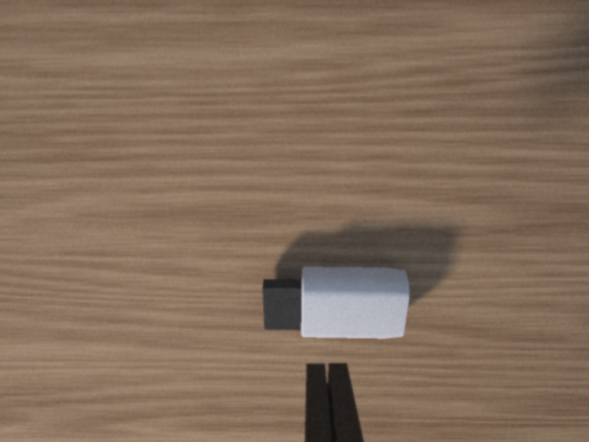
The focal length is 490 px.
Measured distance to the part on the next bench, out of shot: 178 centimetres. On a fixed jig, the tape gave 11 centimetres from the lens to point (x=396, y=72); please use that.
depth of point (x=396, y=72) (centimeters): 11
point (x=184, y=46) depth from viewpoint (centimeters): 11
